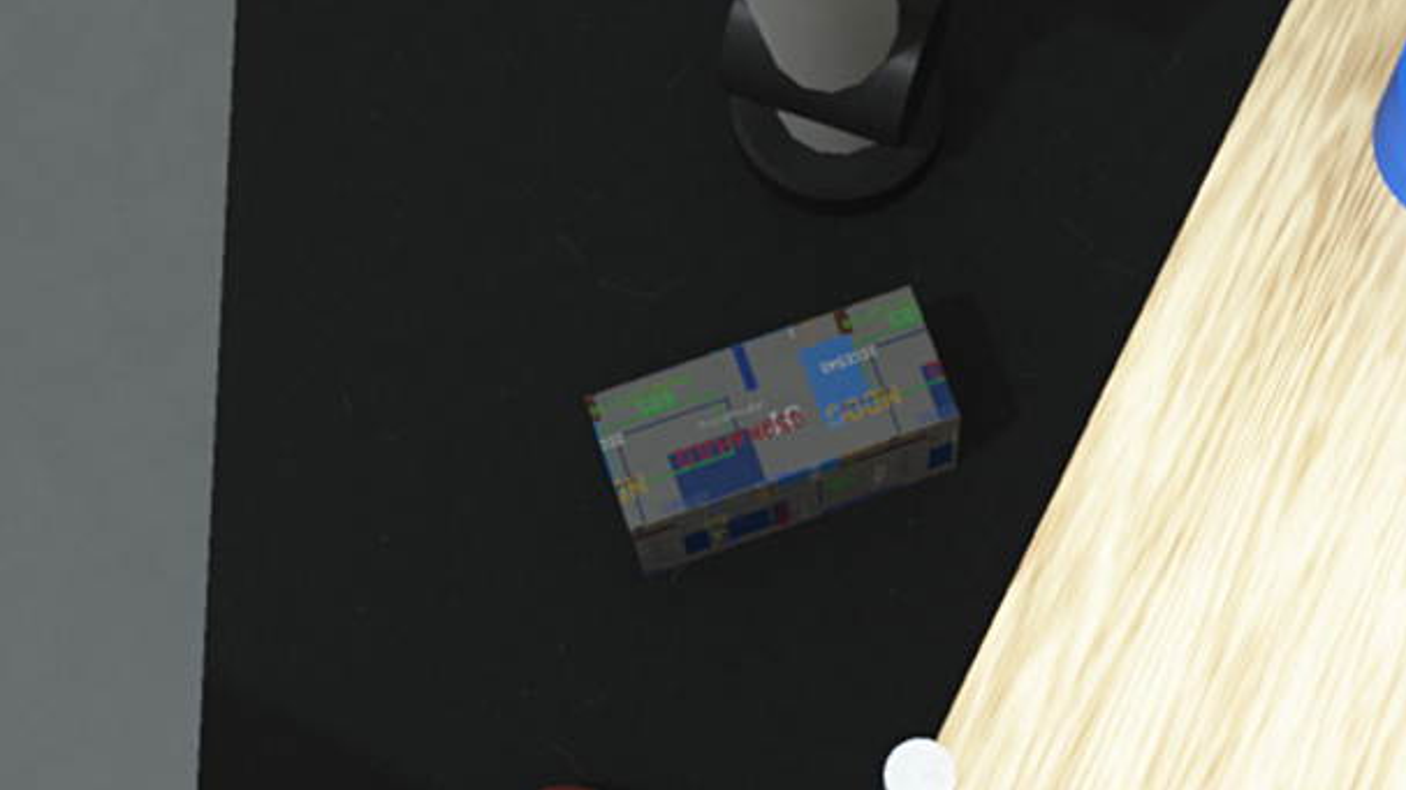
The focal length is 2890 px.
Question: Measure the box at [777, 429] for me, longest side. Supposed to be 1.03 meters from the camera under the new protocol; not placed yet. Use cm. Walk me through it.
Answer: Depth ≈ 135.2 cm
Edges: (617, 486), (943, 373)
Size in the image = √((943 - 617)² + (486 - 373)²) = 345 px
True size = depth × size in the image / focal length = 135.2 × 345 / 2890 = 16.1 cm
